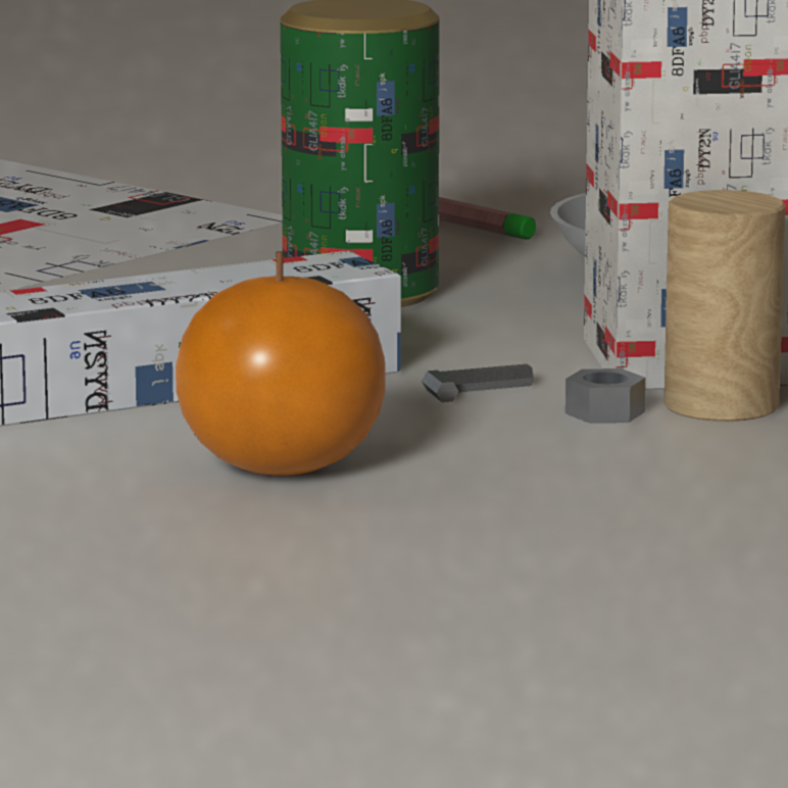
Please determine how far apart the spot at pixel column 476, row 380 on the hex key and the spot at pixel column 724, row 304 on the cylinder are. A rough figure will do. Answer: Around 0.1 meters.
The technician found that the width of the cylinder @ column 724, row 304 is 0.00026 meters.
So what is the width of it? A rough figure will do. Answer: Roughly 0.04 meters. The 0.00026 meters figure must have the wrong number or unit.
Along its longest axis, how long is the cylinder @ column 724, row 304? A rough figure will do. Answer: Around 0.08 meters.
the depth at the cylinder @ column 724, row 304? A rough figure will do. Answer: Around 1.18 meters.
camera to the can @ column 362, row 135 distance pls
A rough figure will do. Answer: Around 1.33 meters.
